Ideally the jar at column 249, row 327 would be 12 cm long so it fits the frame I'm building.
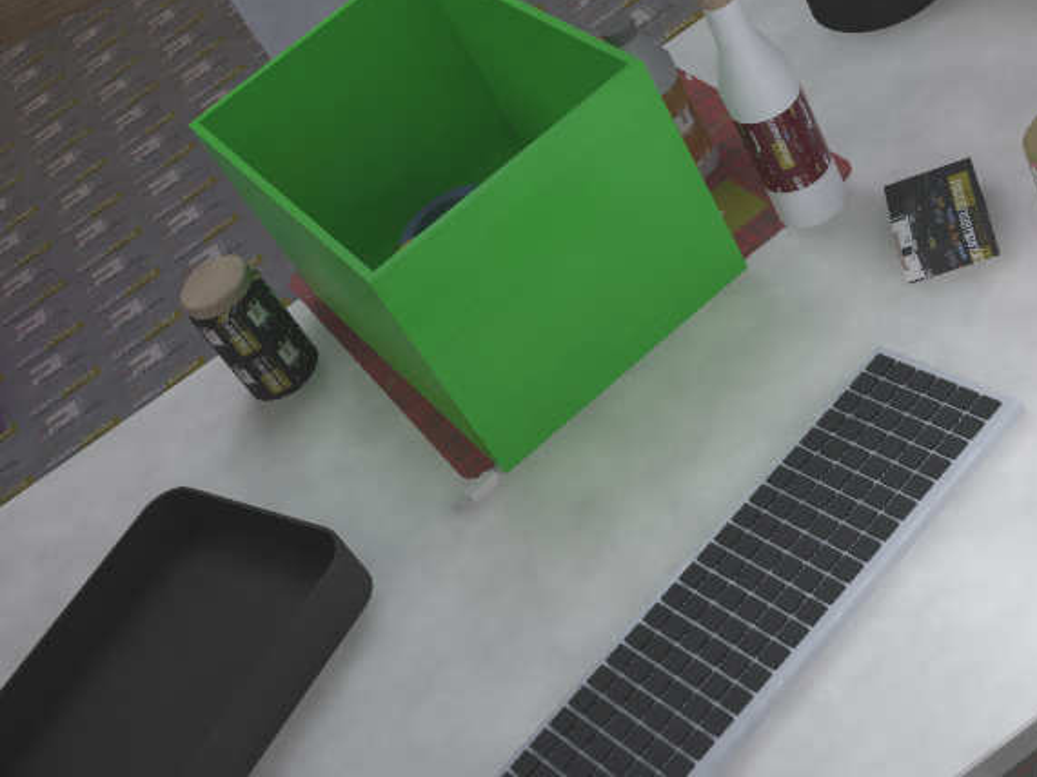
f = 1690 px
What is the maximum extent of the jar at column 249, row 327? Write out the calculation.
Depth ~ 150.7 cm
Opposite edges: (201, 267), (296, 388)
Size in pixels = sqrt((296 - 201)**2 + (388 - 267)**2) = 154 px
True size = depth * size in pixels / focal length = 150.7 * 154 / 1690 = 13.7 cm
